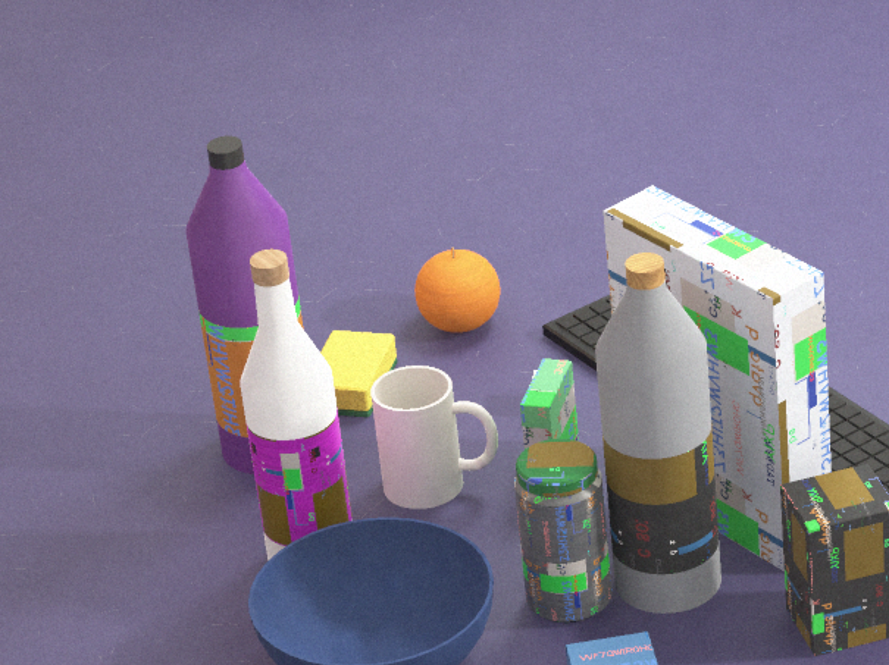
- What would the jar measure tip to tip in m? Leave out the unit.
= 0.15
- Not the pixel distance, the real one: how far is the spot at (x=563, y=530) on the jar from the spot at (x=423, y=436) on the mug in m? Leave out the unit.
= 0.22
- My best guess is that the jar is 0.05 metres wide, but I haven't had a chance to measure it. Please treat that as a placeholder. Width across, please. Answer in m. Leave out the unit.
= 0.07
